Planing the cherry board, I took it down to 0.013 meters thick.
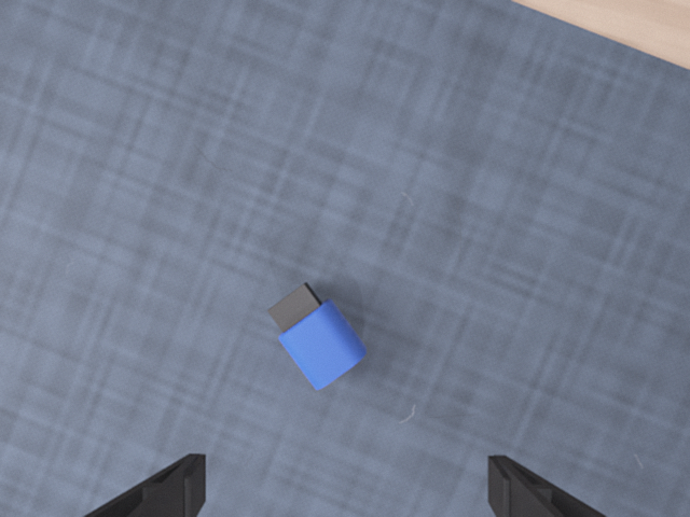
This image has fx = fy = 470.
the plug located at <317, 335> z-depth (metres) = 0.17
